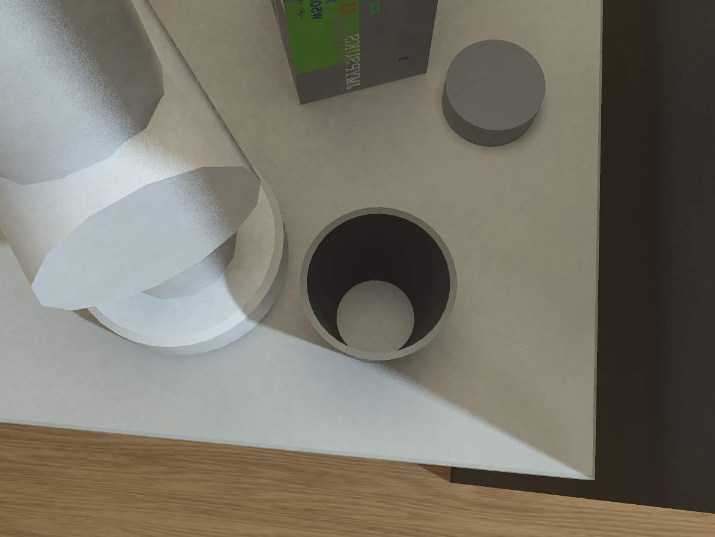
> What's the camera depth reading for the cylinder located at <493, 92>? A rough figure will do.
It's 17 inches away.
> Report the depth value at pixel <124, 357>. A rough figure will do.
It's about 16 inches away.
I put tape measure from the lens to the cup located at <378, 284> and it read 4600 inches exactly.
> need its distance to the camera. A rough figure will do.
4600 inches can't be right. It looks like about 16 inches.
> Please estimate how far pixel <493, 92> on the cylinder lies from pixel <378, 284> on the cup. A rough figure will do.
It comes to 5 inches.
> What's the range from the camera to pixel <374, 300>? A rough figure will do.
Roughly 16 inches.
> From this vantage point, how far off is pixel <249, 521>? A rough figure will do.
I'd say 48 inches.
